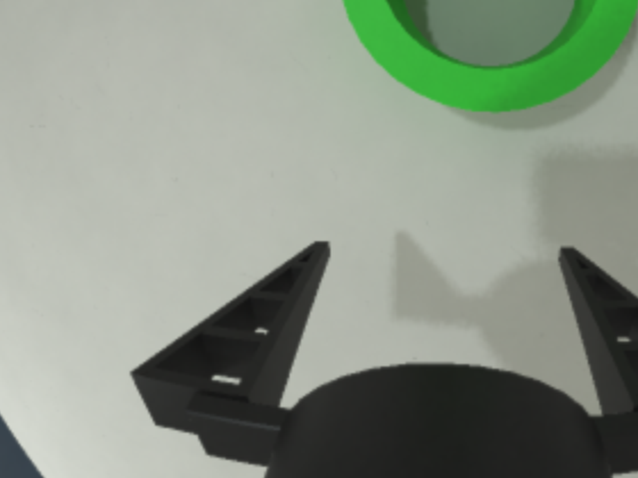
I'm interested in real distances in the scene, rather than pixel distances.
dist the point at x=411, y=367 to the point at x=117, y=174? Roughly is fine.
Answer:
I'd say 25 centimeters.
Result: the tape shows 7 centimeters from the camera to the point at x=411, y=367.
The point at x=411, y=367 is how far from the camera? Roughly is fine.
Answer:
The depth is 7 centimeters.
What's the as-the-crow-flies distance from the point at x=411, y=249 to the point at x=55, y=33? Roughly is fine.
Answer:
24 centimeters
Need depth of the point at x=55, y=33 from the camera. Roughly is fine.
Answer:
25 centimeters from the camera.
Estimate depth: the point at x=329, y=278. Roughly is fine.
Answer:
That's 25 centimeters.
